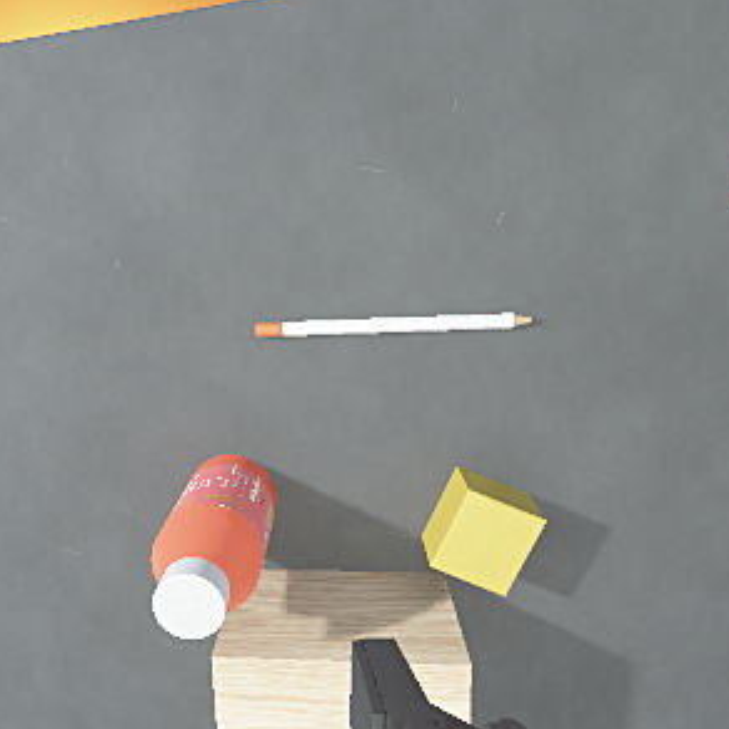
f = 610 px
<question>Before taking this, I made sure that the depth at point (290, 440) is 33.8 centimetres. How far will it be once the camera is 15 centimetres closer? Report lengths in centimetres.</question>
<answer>18.8 centimetres</answer>
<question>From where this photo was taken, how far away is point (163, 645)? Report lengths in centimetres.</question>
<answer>~36.3 centimetres</answer>
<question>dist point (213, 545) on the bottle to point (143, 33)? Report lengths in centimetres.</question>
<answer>~24.8 centimetres</answer>
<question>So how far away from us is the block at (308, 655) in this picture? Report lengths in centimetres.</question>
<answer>~28.3 centimetres</answer>
